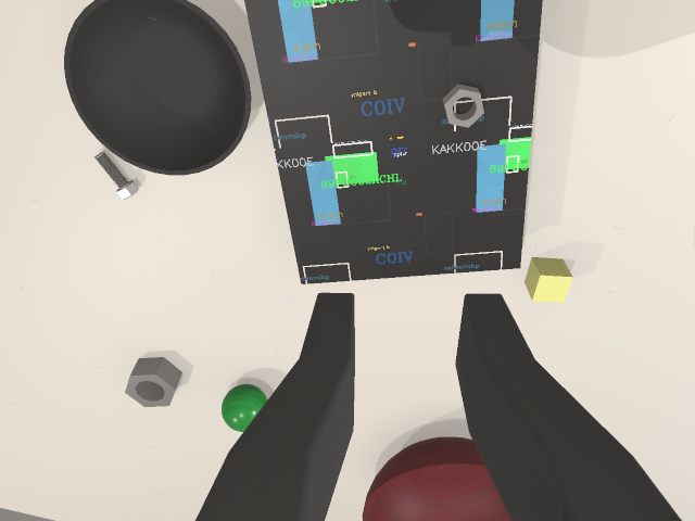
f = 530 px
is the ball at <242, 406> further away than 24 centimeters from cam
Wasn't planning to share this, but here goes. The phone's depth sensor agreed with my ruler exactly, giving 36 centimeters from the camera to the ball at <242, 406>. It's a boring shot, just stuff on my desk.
Yes

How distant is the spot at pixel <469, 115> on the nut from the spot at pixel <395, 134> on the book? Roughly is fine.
Straight line: 4 centimeters.

